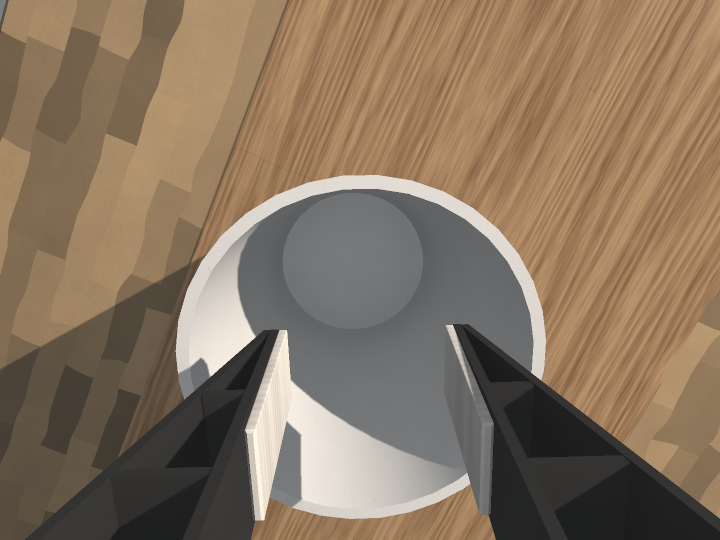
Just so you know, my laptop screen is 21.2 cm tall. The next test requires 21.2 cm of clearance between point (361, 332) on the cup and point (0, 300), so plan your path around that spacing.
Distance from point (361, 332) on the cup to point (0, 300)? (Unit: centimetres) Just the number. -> 14.5
